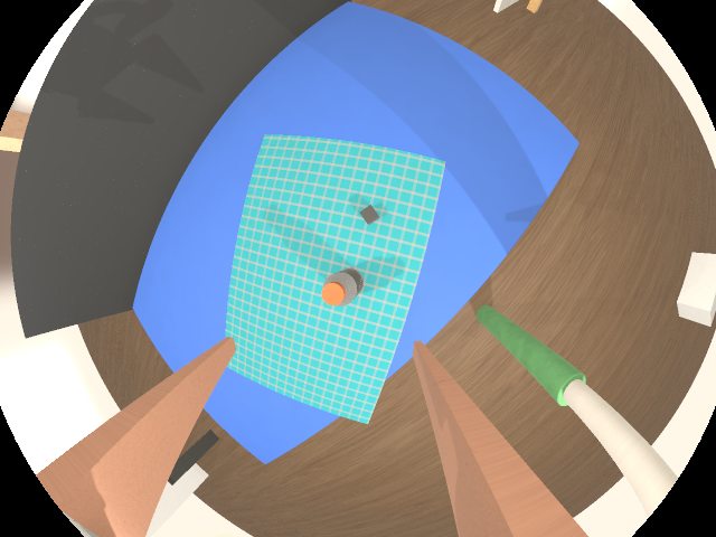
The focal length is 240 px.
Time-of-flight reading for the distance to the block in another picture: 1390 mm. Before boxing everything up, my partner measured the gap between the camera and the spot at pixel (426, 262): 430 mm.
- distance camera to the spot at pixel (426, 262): 430 mm
